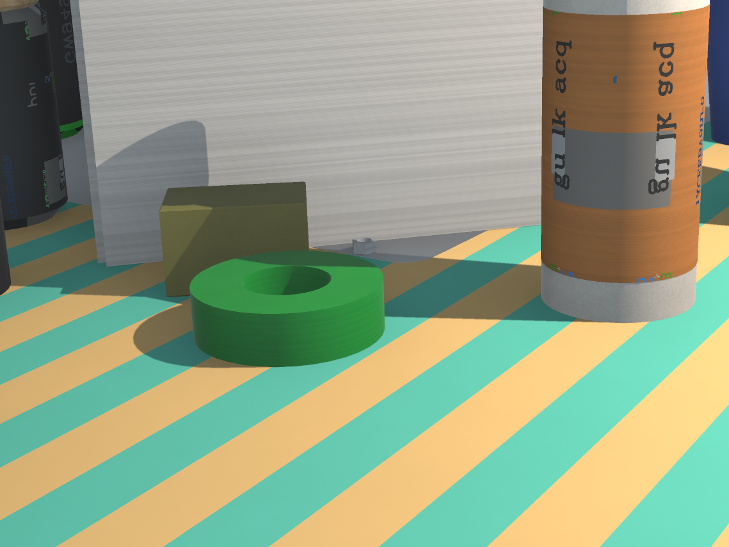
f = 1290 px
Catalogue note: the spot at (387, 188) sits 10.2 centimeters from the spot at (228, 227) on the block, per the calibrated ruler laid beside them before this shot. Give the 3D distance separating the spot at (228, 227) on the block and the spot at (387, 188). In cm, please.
10.2 centimeters
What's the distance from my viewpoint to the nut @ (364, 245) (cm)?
61.2 centimeters
